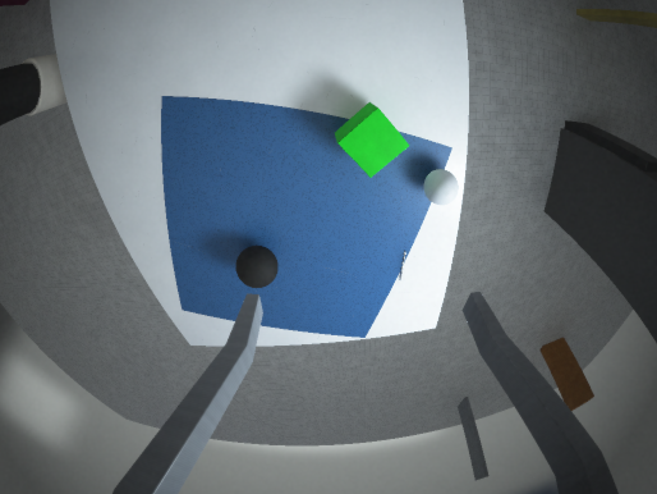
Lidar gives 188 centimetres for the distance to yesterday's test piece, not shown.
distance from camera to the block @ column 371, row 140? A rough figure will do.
25 centimetres
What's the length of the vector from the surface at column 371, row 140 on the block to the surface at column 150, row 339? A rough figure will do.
228 centimetres
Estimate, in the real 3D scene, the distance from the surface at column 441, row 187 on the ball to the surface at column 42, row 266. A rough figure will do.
262 centimetres
